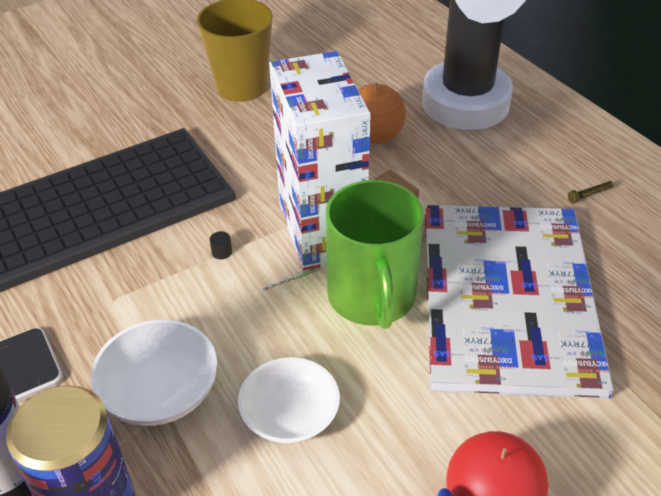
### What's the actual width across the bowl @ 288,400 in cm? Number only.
8.3

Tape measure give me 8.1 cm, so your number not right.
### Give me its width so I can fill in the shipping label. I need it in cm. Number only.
8.1

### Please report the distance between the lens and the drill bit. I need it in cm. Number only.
80.2

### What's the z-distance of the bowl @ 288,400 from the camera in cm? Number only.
70.4

